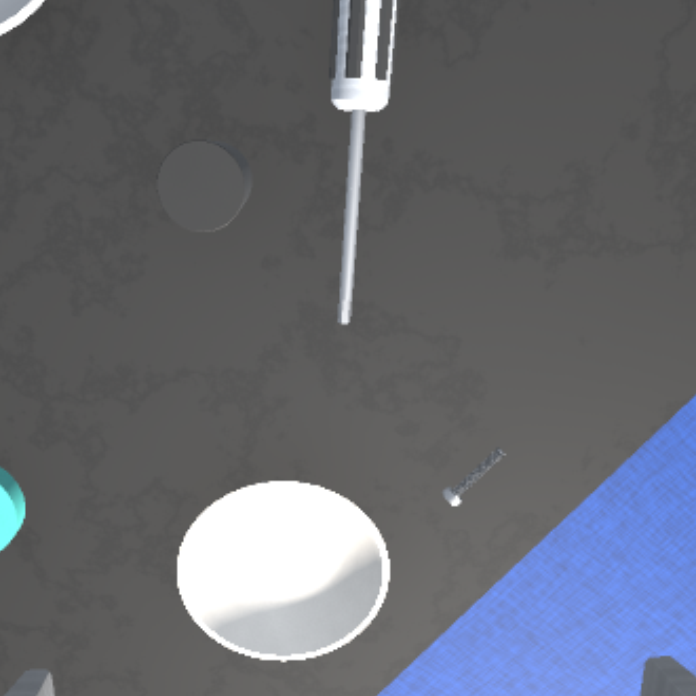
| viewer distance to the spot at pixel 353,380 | 30.6 centimetres |
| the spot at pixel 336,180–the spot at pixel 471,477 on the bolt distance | 15.1 centimetres |
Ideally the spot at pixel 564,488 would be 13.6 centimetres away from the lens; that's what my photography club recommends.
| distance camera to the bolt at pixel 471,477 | 31.8 centimetres |
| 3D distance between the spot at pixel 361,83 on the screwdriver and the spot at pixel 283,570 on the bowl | 22.6 centimetres |
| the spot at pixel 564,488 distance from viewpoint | 33.2 centimetres |
